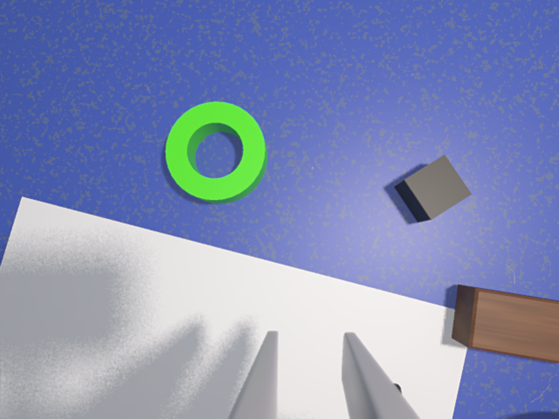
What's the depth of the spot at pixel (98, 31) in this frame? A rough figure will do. 0.26 metres
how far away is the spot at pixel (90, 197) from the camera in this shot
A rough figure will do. 0.25 metres
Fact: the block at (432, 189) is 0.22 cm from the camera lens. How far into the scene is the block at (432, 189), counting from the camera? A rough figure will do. Roughly 0.22 metres. The 0.22 cm figure must have the wrong number or unit.
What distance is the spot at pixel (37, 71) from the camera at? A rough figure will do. 0.26 metres
